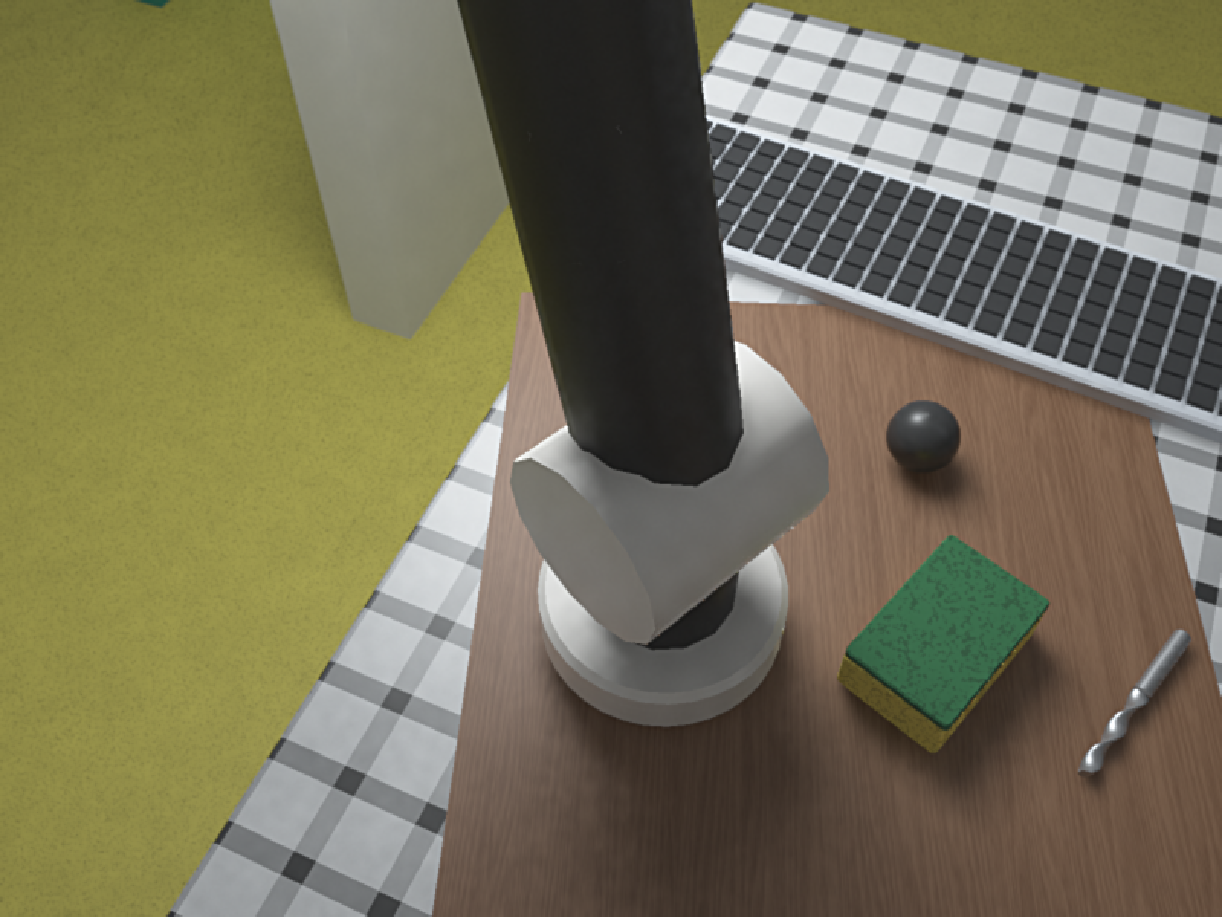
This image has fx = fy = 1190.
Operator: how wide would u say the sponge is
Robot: 6.4 cm.
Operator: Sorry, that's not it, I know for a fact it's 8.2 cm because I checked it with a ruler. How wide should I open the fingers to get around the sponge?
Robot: 8.2 cm.
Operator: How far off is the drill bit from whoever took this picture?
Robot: 78.8 cm.
